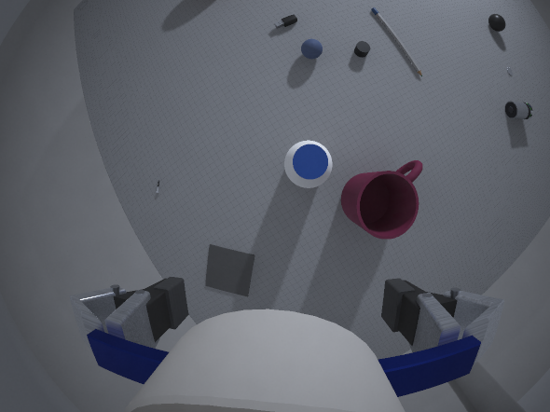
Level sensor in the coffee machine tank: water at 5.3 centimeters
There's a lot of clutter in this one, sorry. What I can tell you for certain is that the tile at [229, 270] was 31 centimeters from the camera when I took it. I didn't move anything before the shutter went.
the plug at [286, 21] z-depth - 25.7 centimeters.
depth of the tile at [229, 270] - 31 centimeters.
